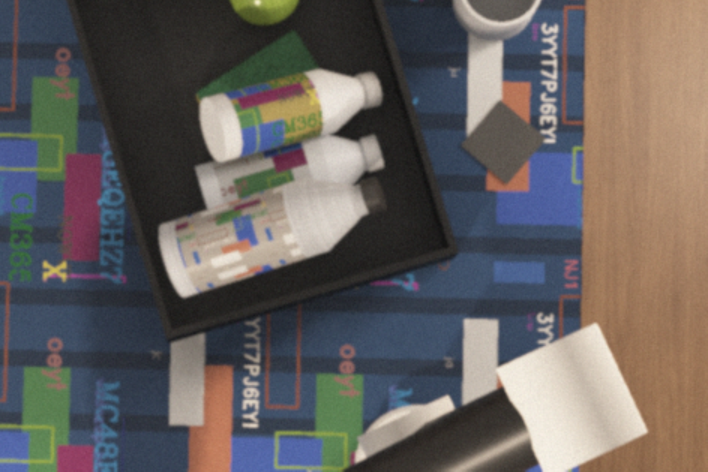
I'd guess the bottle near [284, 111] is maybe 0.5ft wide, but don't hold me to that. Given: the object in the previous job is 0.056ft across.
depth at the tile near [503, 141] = 11ft.
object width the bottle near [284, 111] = 0.2ft.
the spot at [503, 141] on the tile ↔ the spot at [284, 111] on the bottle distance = 0.7ft.
